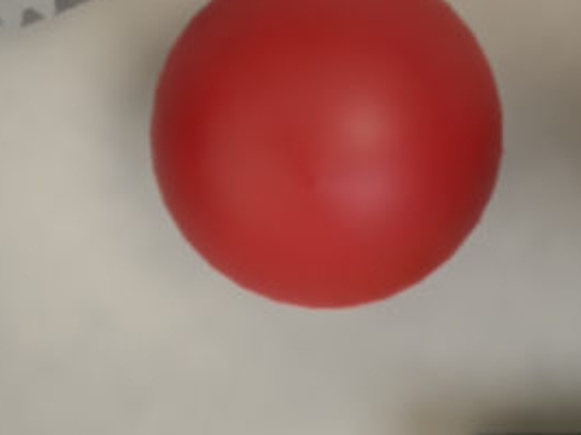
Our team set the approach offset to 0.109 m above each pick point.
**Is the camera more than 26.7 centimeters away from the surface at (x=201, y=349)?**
no

